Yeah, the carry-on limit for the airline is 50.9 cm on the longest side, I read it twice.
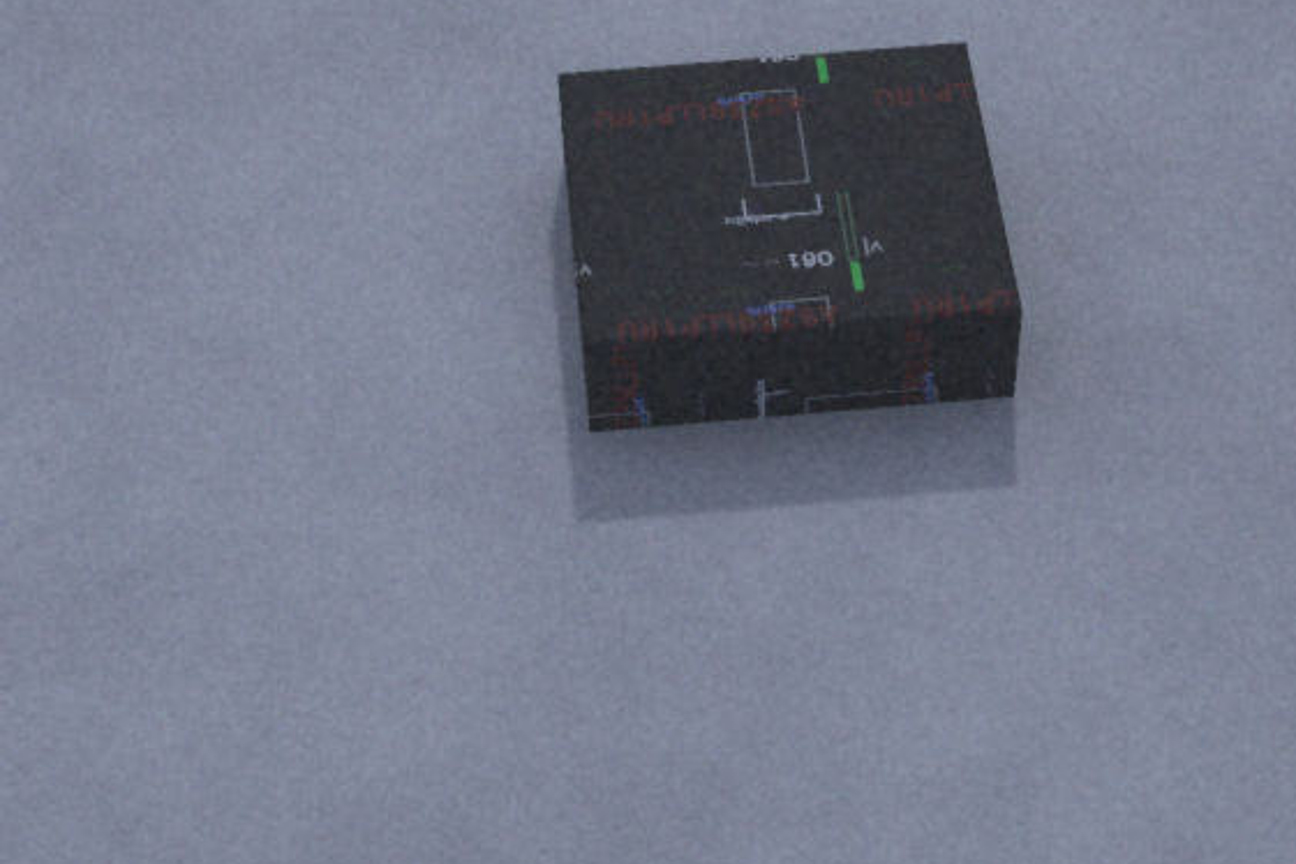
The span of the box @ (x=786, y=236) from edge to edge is 8.5 cm.
